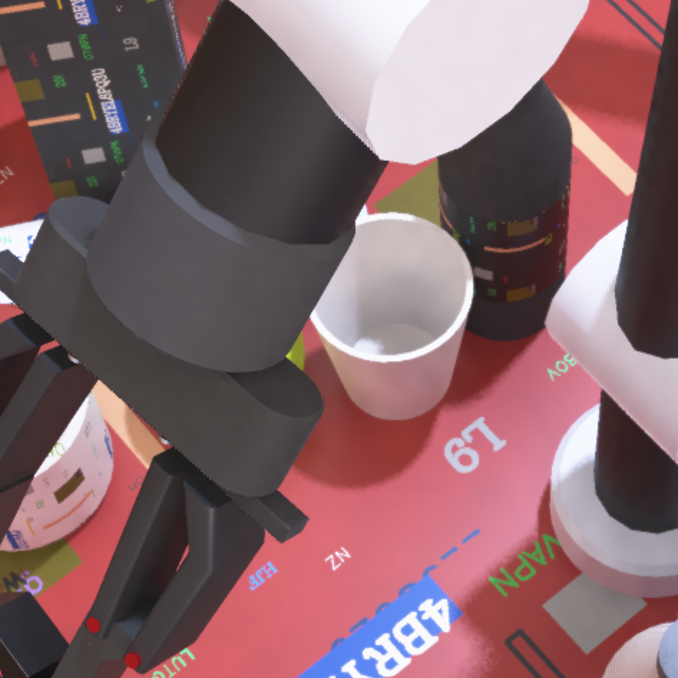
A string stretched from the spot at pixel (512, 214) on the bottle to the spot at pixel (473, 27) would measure 18 inches.
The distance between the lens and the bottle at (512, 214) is 37 inches.
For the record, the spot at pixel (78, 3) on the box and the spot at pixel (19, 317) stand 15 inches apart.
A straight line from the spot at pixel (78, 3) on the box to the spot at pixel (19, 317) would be 15 inches long.
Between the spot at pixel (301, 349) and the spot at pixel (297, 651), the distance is 5 inches.
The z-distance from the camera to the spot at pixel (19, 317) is 23 inches.
